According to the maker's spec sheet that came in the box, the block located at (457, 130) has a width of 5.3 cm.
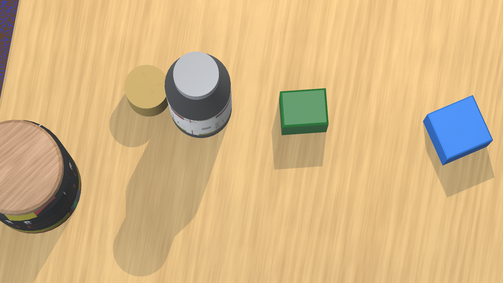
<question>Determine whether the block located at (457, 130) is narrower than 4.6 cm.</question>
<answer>No.</answer>
